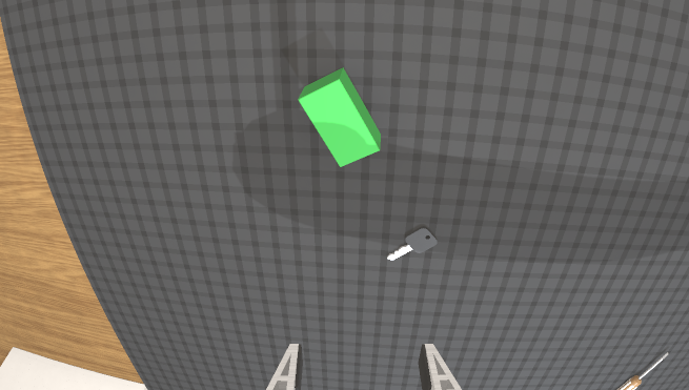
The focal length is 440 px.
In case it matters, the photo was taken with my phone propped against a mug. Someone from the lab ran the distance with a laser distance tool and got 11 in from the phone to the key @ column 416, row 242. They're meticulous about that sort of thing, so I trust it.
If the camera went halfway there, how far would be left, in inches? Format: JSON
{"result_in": 5.5}
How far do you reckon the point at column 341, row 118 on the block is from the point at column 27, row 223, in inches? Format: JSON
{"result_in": 46.4}
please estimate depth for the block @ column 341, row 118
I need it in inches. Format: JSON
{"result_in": 8.6}
